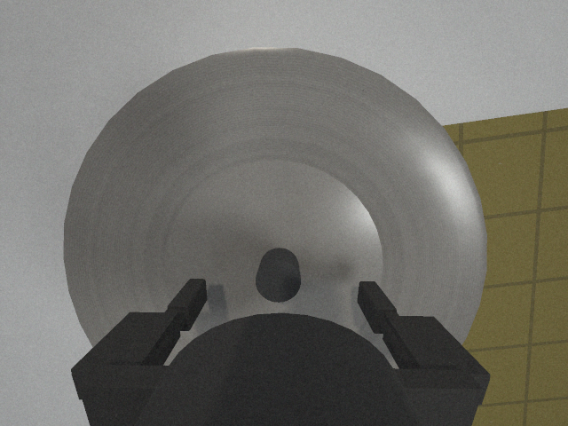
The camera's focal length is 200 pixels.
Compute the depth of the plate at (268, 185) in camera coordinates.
About 11.6 centimetres
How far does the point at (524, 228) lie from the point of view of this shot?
About 12.2 centimetres
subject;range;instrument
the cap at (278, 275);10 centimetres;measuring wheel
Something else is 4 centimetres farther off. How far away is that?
14 centimetres
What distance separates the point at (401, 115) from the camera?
About 9.4 centimetres
